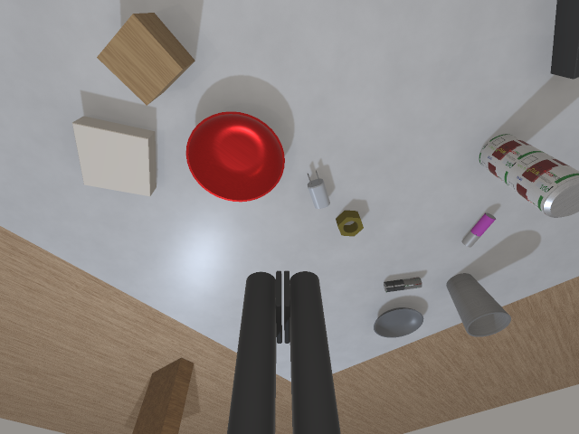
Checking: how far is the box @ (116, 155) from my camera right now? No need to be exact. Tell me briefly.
I'd estimate 37 centimeters.

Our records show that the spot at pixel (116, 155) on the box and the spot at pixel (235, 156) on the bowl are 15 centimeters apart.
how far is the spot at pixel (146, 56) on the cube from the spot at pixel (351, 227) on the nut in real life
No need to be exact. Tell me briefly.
I get 36 centimeters.

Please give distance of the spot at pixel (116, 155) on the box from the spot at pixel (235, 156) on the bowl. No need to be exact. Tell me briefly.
From what you told me, 15 centimeters.

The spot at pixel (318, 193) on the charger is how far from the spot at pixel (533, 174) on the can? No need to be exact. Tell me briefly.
It comes to 25 centimeters.

